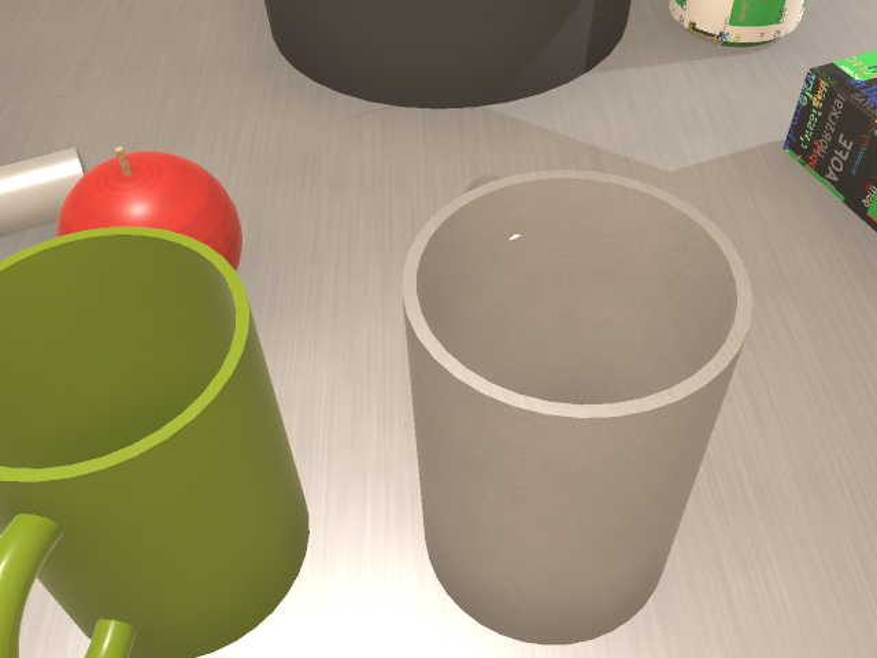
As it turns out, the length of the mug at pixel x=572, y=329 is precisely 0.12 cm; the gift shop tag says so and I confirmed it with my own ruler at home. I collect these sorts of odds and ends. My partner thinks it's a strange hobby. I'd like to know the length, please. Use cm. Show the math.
0.12 cm can't be right, so I'll go by the picture.
Depth ≈ 22.0 cm
Opposite edges: (465, 611), (619, 176)
Apparent size = √((619 − 465)² + (611 − 176)²) = 461 px
Focal length ≈ 860 px
Actual size = depth × apparent size / focal length = 22.0 × 461 / 860 = 11.8 cm
